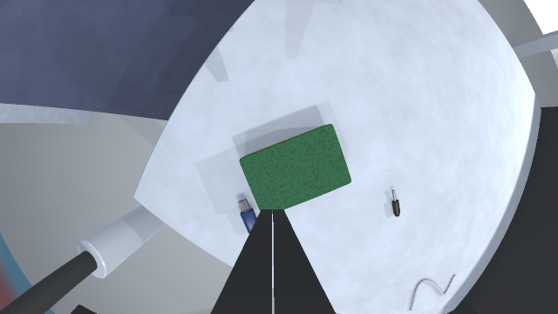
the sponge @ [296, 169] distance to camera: 231mm
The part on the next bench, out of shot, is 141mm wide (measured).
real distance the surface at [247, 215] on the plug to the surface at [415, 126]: 270mm
